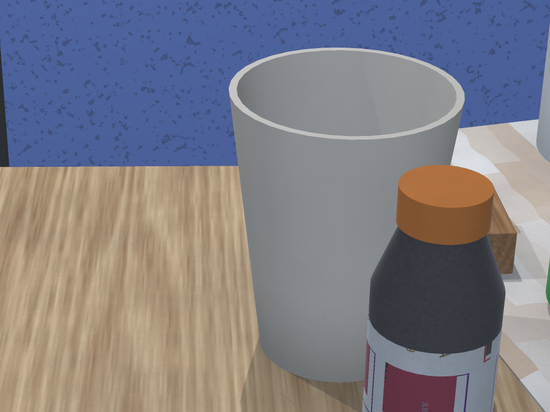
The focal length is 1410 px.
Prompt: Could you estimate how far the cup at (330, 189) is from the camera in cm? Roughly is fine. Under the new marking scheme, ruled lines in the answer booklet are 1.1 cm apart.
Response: 51 cm

